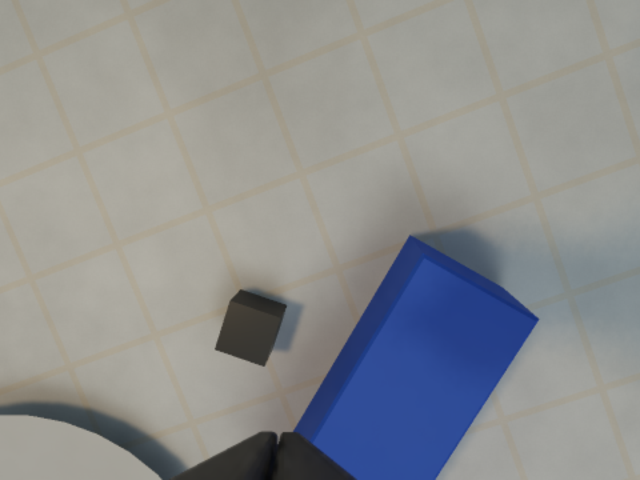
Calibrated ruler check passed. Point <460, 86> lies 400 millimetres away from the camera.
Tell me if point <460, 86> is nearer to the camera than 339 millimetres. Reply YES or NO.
NO
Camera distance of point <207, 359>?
Around 438 millimetres
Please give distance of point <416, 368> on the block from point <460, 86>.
Around 194 millimetres
